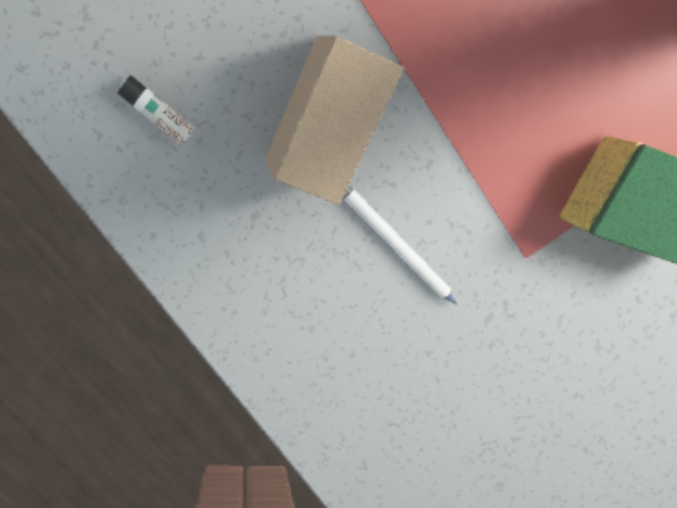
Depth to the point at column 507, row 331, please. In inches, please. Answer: About 18.7 inches.
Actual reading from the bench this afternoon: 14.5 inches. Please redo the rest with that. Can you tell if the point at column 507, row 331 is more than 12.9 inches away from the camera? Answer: Yes.
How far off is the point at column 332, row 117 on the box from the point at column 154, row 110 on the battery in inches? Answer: About 3.4 inches.
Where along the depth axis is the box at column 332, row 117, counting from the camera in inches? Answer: About 10 inches.
